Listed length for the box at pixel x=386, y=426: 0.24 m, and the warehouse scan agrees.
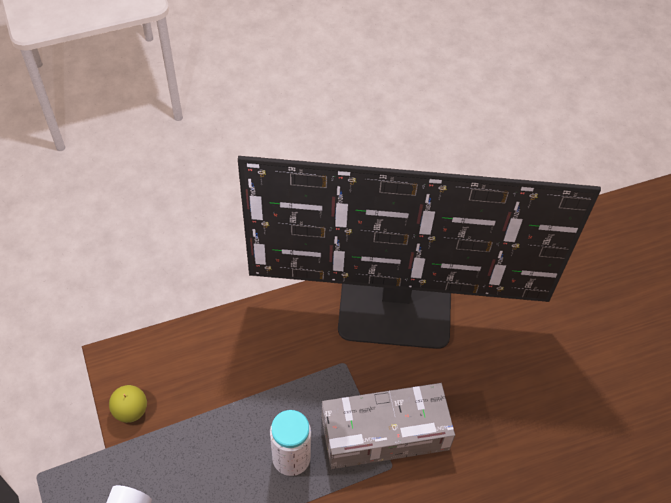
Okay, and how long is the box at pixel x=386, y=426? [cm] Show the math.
Actual size ≈ 24.0 cm, as given
So the length is 24.0 cm.
